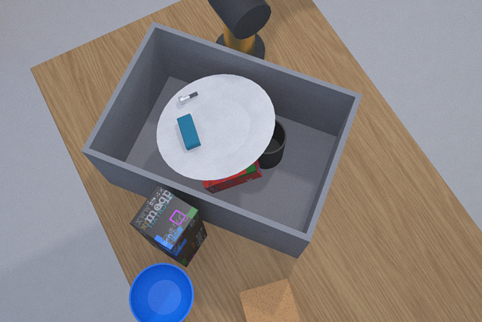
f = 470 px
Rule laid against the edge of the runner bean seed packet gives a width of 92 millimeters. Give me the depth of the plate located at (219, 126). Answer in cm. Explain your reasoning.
True size ≈ 20.5 cm
Edge pixels: (158, 149), (273, 105)
Apparent size = √((273 − 158)² + (149 − 105)²) = 123 px
Distance from the camera = focal length × true size ÷ apparent size = 470 × 20.5 ÷ 123 = 78.3 cm
